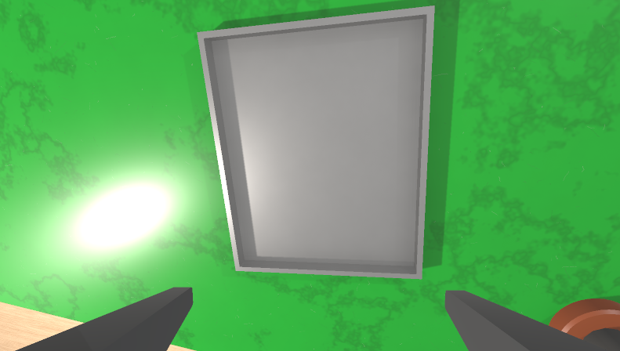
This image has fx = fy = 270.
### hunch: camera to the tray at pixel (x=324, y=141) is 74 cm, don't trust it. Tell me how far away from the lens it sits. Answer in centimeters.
30.8

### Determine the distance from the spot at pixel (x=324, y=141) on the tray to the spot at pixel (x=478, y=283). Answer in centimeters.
25.2

